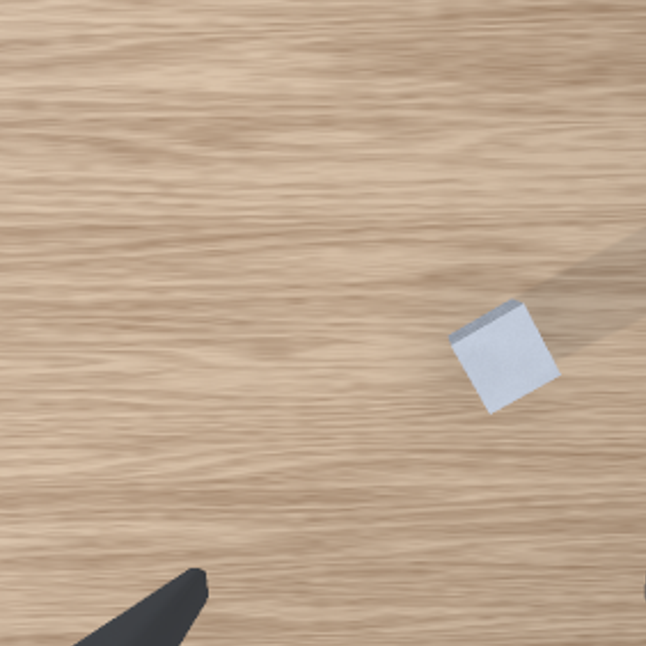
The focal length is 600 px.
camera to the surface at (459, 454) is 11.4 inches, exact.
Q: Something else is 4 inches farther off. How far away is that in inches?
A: 15.4 inches.
